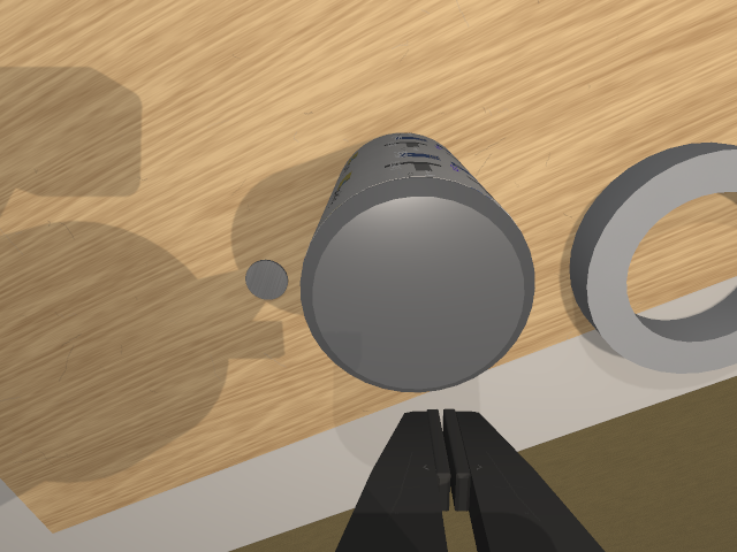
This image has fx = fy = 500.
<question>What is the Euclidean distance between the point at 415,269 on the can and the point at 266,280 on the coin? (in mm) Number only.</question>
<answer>149</answer>
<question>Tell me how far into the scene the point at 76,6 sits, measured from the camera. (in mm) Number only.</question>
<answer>221</answer>
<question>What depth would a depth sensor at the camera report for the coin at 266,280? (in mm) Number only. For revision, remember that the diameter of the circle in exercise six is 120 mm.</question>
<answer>265</answer>
